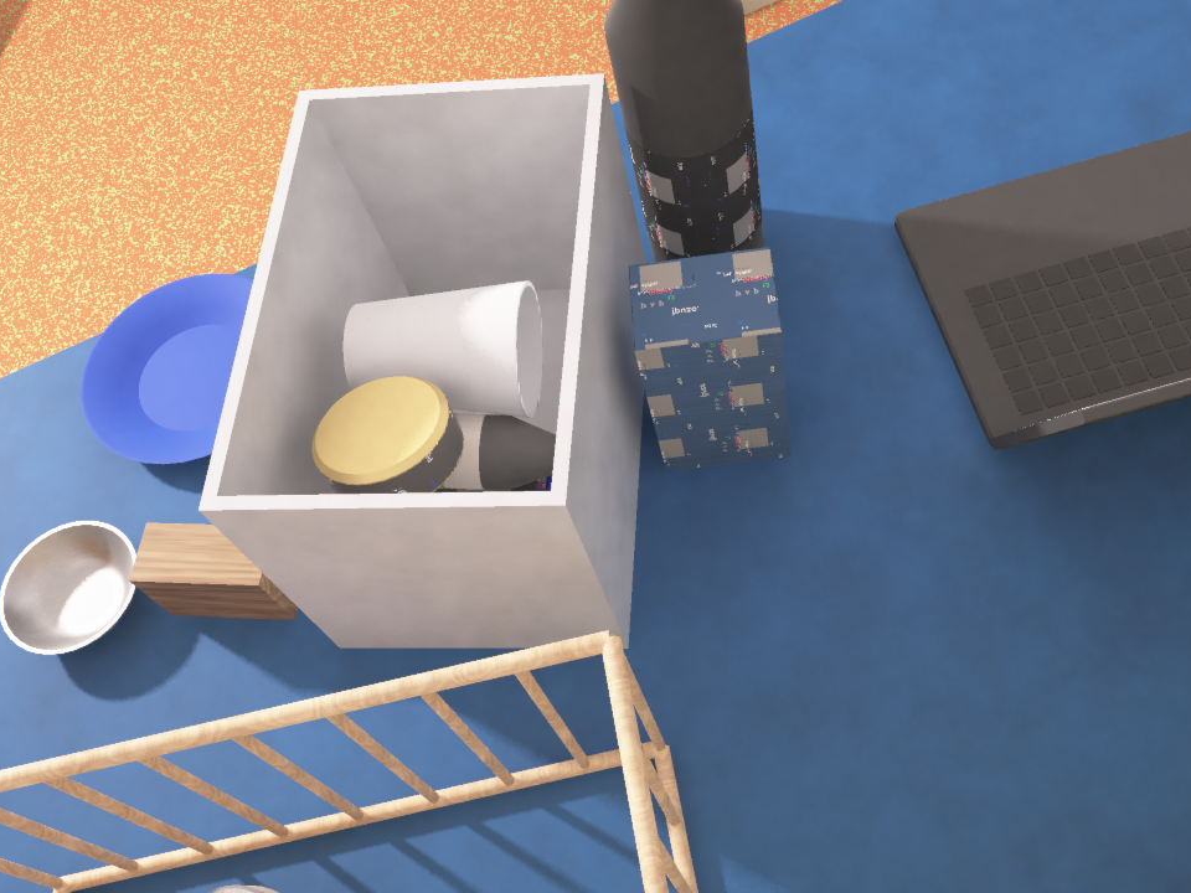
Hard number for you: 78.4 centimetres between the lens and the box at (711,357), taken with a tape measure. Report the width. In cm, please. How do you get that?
Depth = 78.4 cm (as stated)
Endpoints: (639, 369), (782, 351)
Size in pixels = sqrt((782 - 639)**2 + (369 - 351)**2) = 144 px
Focal length ~ 1270 px
Real size = depth * size in pixels / focal length = 78.4 * 144 / 1270 = 8.9 cm
